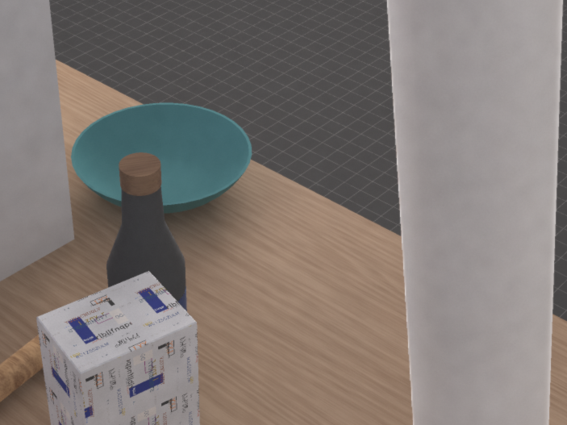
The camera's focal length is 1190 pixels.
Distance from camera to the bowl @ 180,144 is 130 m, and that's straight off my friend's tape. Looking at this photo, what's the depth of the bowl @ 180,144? I think there's been a mix-up: it looks like 126.6 centimetres, not 130 m.
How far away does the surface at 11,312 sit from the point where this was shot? 106.8 centimetres
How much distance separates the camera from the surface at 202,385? 100.2 centimetres
